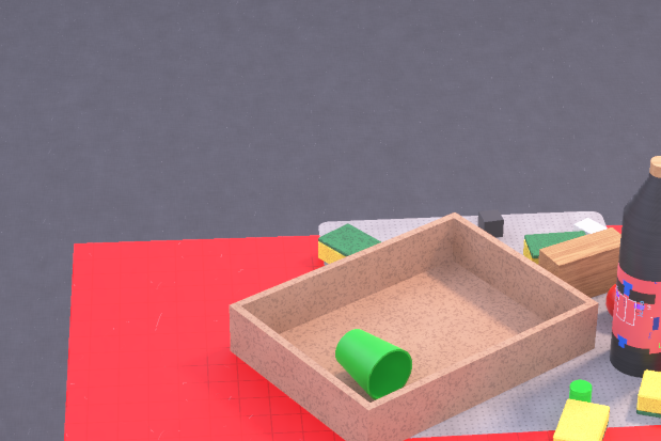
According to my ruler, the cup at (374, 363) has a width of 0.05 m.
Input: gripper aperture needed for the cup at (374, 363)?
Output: 0.05 m.
